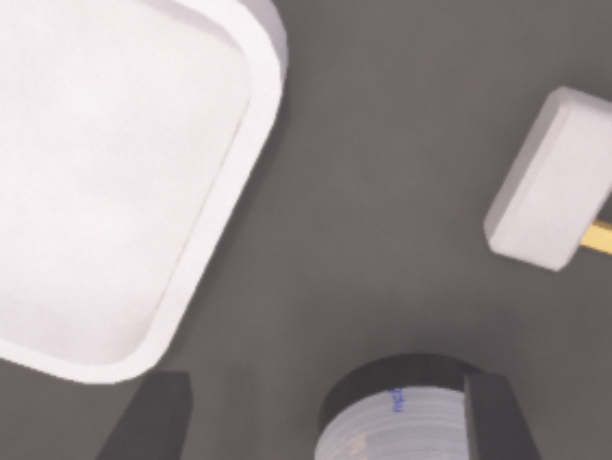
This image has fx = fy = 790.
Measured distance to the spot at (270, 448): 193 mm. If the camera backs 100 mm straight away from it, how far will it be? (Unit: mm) 293 mm
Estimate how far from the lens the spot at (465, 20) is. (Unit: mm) ~134 mm
